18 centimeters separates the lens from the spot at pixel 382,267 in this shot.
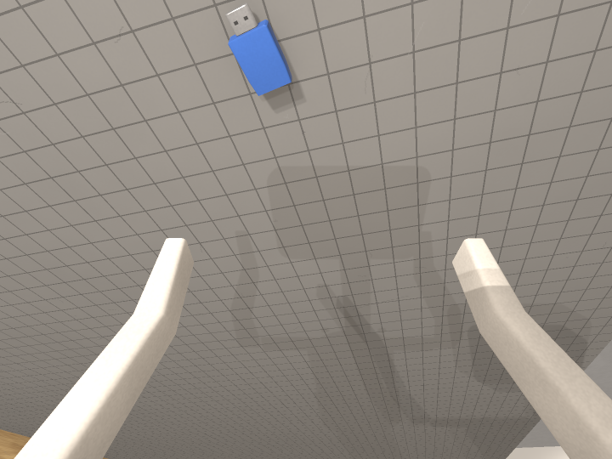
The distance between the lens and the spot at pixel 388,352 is 26 centimeters.
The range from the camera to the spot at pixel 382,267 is 18 centimeters.
